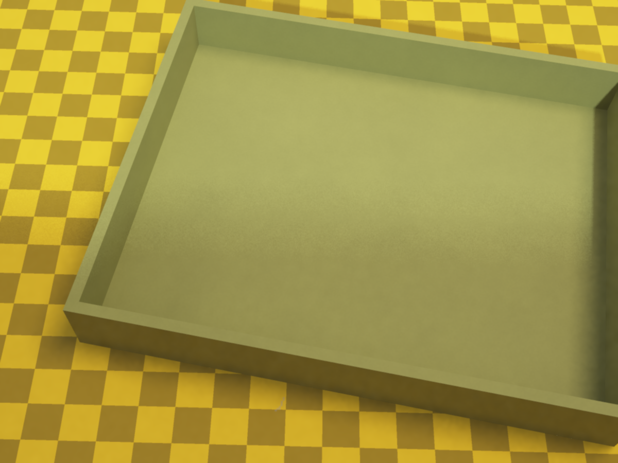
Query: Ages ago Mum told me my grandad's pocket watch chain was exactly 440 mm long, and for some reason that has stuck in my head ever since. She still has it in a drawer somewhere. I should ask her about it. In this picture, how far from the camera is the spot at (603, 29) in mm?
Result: 377
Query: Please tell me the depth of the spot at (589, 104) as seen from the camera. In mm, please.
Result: 346
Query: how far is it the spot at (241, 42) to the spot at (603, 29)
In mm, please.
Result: 166
